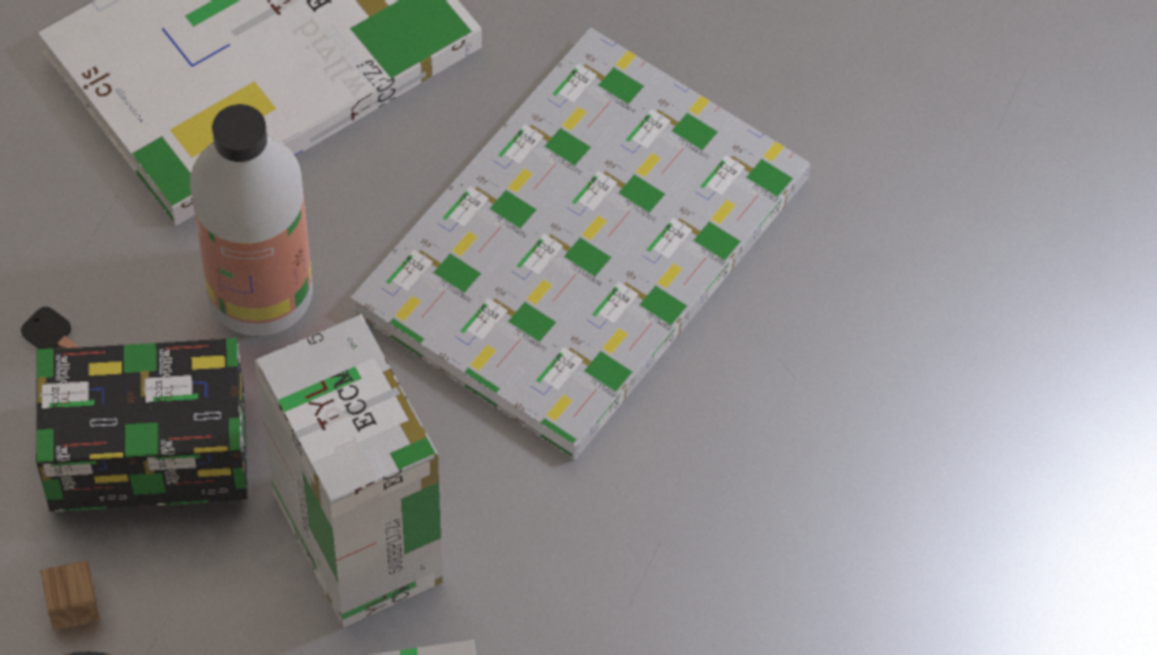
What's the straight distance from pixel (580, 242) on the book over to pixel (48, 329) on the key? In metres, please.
0.32 m
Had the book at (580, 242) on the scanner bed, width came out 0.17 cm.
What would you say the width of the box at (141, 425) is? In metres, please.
0.12 m
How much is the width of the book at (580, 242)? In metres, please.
I think there's been a mix-up: it looks like 0.17 m, not 0.17 cm.
